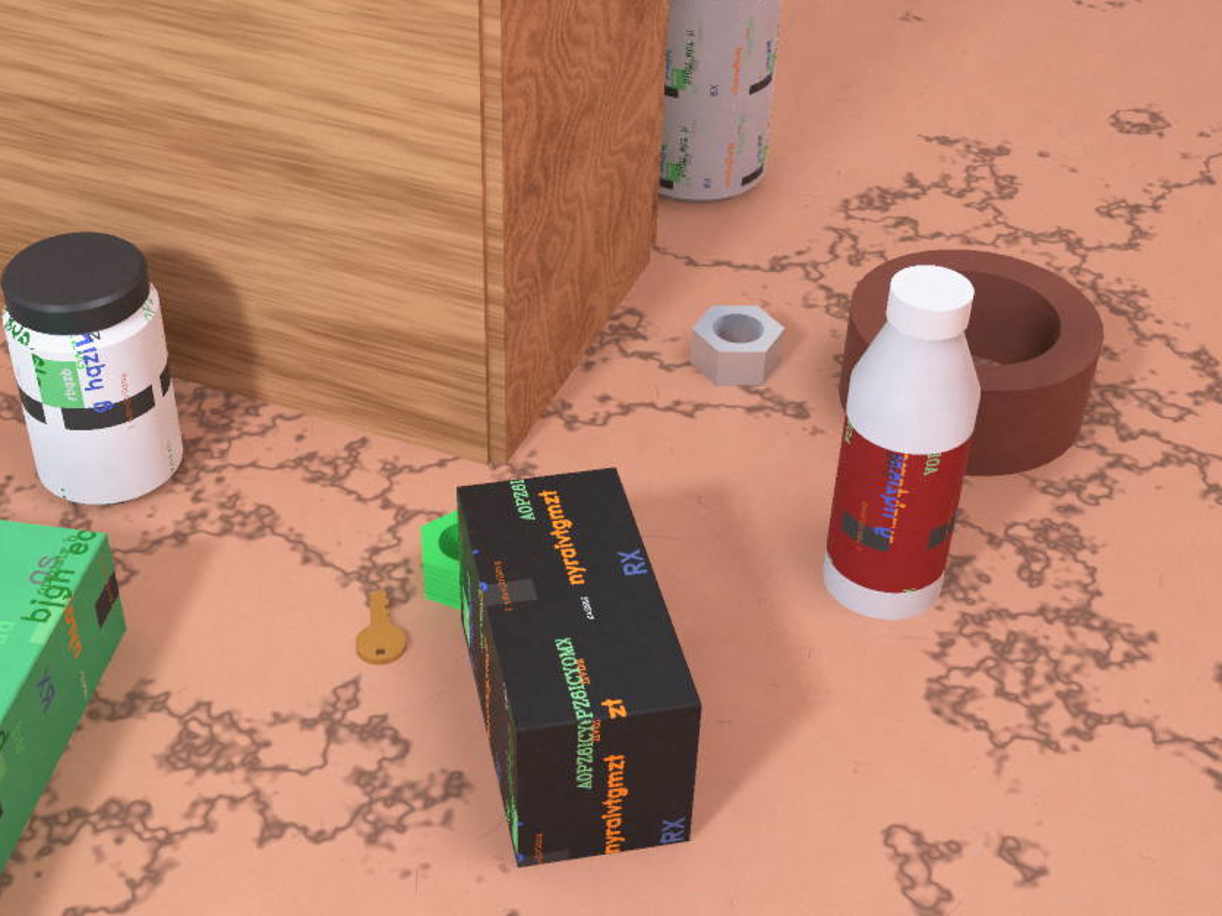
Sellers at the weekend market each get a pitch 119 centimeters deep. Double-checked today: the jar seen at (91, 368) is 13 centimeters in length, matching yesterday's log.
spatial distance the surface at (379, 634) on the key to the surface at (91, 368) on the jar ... 18 centimeters
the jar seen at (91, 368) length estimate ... 13 centimeters
